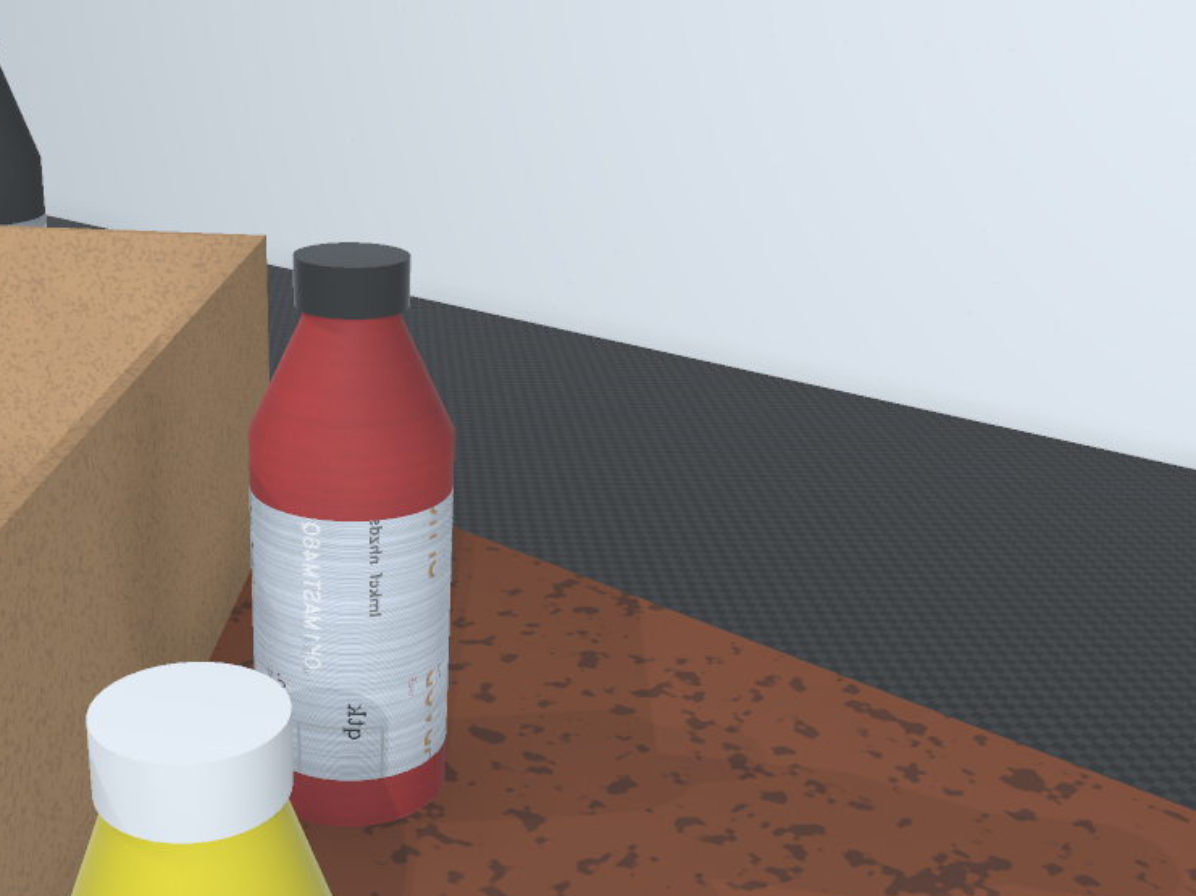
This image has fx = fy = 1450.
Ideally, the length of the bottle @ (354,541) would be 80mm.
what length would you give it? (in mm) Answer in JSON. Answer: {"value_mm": 159}
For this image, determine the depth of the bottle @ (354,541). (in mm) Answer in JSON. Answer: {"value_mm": 369}
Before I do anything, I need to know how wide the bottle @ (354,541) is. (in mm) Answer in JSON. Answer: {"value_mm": 53}
